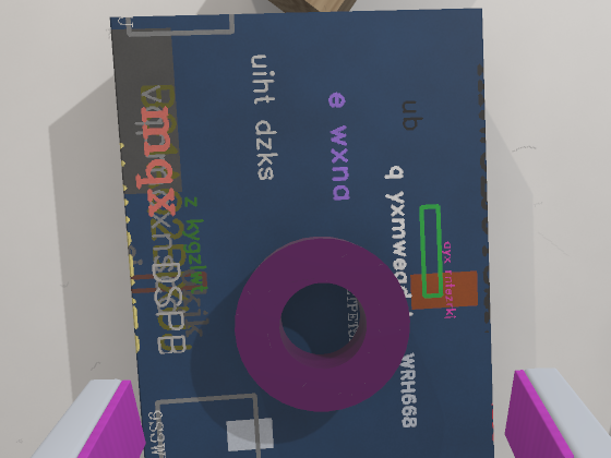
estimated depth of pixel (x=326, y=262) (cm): 17.5
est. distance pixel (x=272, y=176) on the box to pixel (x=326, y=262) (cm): 4.3
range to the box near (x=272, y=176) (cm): 19.3
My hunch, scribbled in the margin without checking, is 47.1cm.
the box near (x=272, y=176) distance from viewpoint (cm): 19.3
